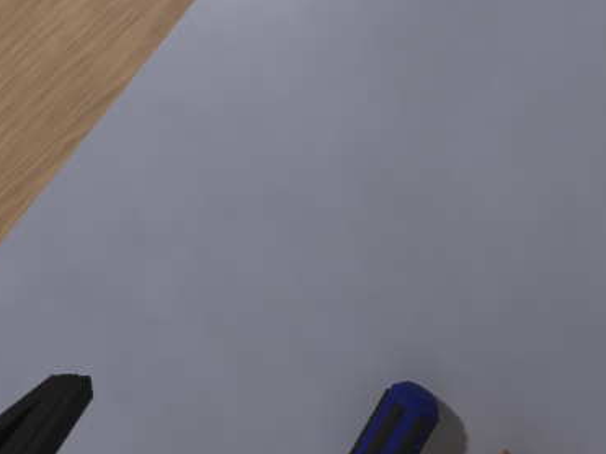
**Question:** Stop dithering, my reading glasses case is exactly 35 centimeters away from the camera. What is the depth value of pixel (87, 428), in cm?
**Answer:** 29.3 centimeters, roughly.

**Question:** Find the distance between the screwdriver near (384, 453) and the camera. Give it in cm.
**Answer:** Estimated at 24.3 centimeters.

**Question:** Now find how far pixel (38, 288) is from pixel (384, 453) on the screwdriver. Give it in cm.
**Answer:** Close to 14.2 centimeters.

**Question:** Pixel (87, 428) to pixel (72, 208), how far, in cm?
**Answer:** roughly 8 centimeters

